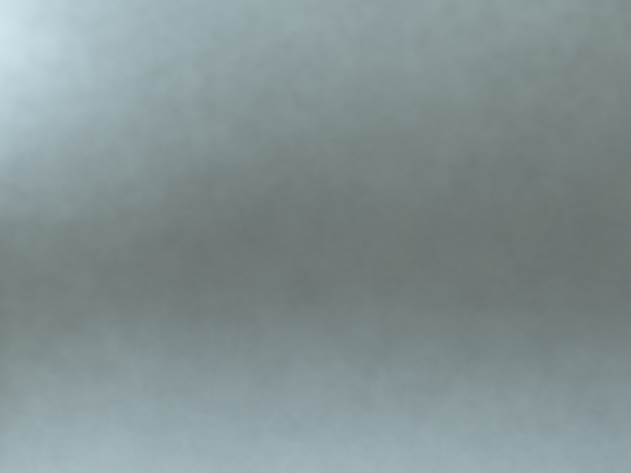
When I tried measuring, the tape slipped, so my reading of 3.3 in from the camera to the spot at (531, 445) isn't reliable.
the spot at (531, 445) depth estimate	4 in
